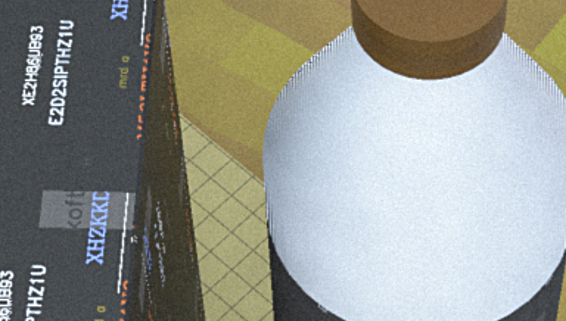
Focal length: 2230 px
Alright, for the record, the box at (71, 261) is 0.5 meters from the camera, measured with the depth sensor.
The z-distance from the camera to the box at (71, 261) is 0.5 meters.
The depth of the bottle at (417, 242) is 0.523 meters.
